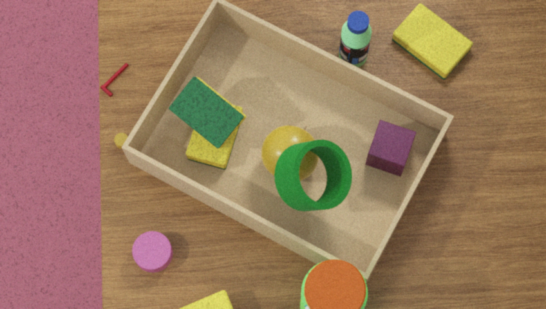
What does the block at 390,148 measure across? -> approximately 0.05 m
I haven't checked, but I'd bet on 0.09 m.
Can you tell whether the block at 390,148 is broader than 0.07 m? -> no
